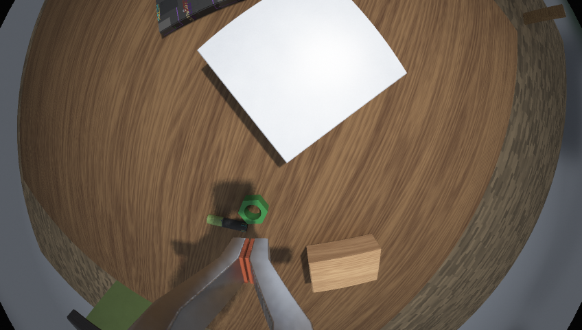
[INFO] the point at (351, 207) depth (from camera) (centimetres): 20.1
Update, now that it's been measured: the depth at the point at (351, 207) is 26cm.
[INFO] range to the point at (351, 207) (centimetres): 26
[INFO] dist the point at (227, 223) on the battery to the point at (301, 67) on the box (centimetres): 20.9
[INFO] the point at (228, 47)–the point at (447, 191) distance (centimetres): 36.8
